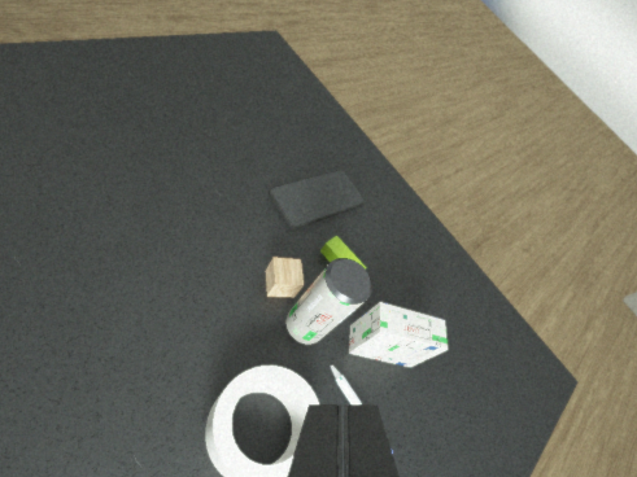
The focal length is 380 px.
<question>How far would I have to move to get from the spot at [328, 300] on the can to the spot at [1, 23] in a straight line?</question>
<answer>1916mm</answer>
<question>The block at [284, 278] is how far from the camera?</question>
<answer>470mm</answer>
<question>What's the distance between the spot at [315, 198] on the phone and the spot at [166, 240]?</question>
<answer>230mm</answer>
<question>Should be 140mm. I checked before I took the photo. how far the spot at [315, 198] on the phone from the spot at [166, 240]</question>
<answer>140mm</answer>
